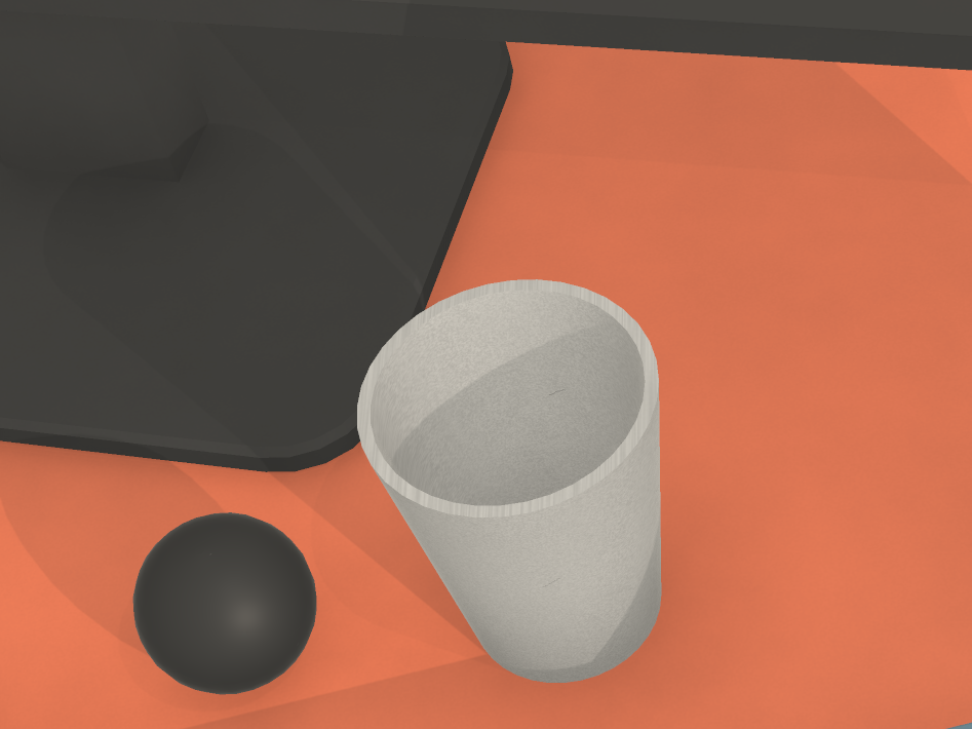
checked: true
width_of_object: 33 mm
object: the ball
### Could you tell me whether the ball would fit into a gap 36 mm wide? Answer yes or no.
Yes

